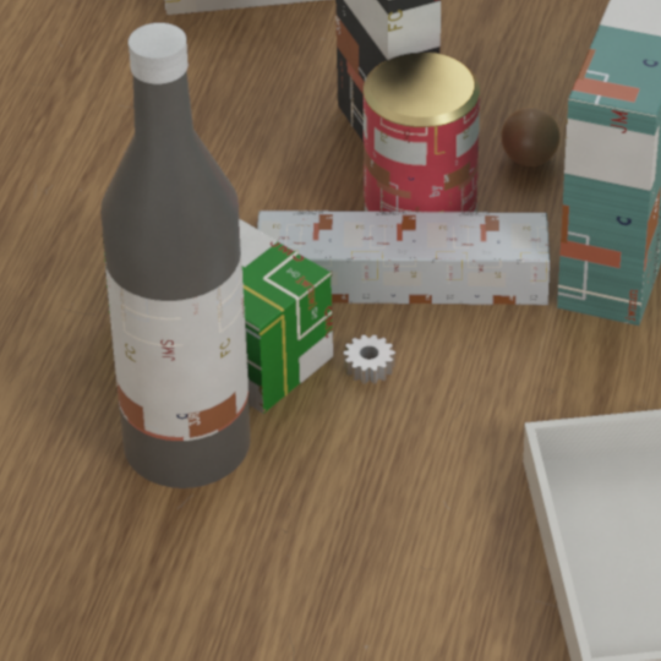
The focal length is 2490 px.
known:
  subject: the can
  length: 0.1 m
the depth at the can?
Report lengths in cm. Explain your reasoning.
True size = 10.0 cm (as stated)
Edge pixels: (421, 53), (421, 211)
Size in pixels = 211 - 53 = 158 px
Depth = focal length * true size / size in pixels = 2490 * 10.0 / 158 = 157.6 cm
